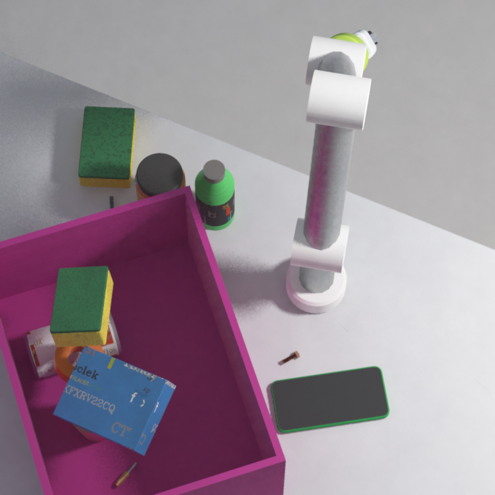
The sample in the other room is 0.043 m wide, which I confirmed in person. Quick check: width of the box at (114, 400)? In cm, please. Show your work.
Distance ~ 236.9 cm
Endpoints: (69, 379), (160, 420)
Apparent size = sqrt((160 - 69)**2 + (420 - 379)**2) = 100 px
Focal length ~ 1840 px
Real size = distance * apparent size / focal length = 236.9 * 100 / 1840 = 12.9 cm
